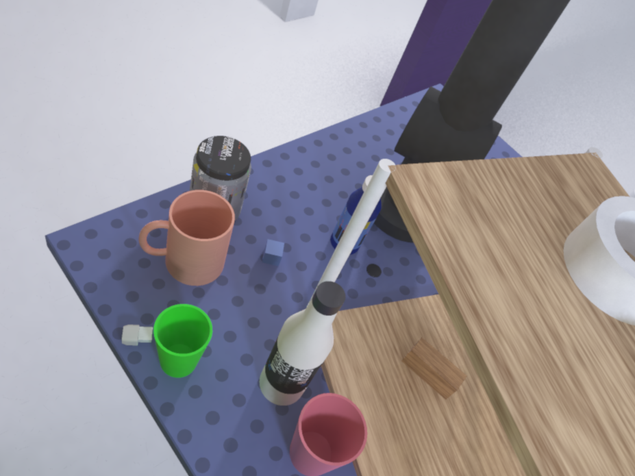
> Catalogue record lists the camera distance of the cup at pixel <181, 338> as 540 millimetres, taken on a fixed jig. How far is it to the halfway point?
270 millimetres
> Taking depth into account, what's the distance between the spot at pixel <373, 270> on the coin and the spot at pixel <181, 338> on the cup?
243 millimetres
